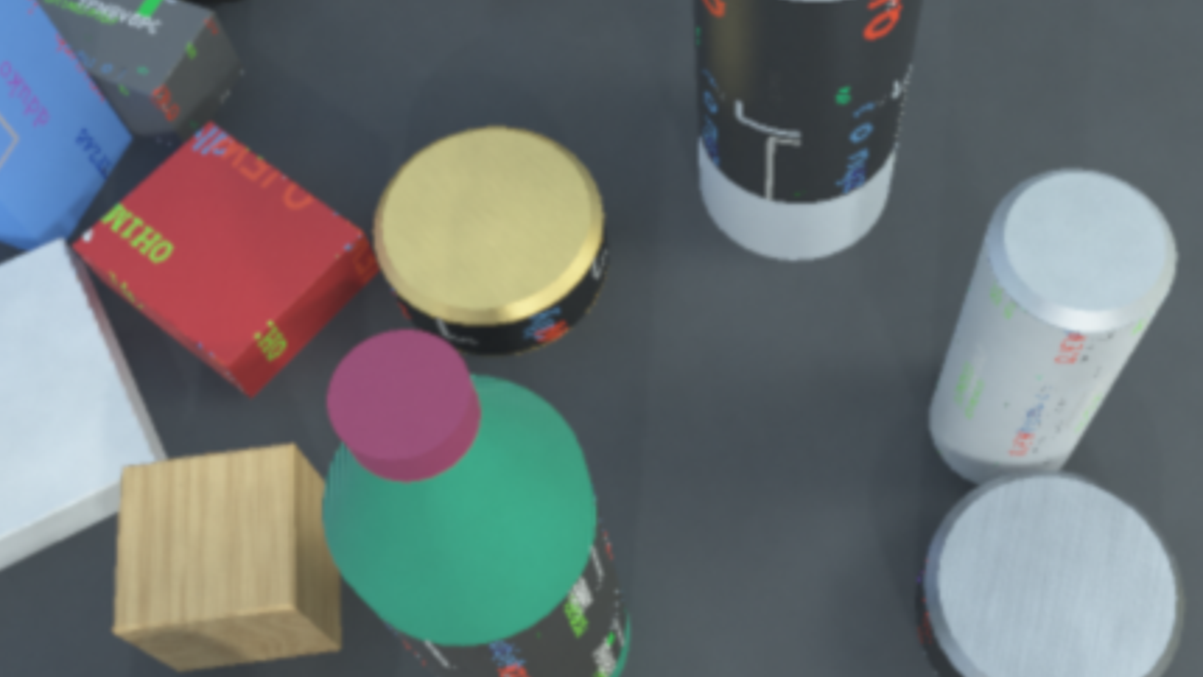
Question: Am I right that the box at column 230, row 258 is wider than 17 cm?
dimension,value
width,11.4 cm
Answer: No.

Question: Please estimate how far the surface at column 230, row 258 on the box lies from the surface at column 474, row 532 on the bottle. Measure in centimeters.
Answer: Approximately 31.5 cm.

